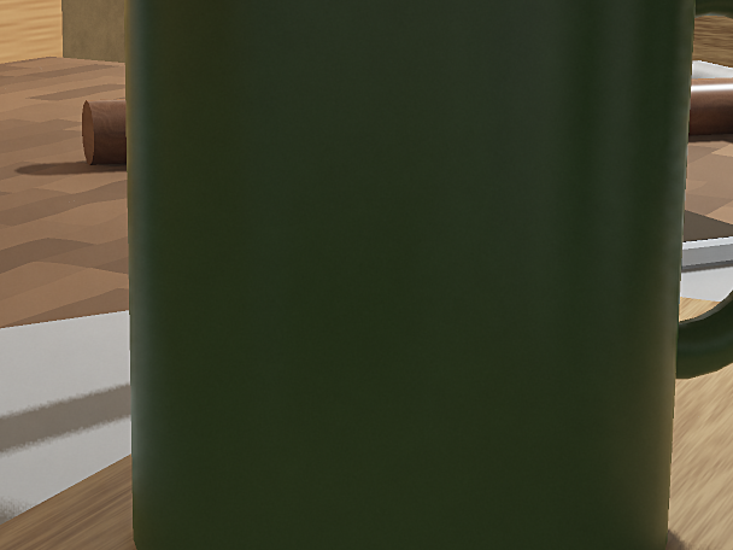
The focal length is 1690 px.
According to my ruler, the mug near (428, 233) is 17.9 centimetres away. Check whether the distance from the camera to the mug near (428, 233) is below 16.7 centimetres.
No.
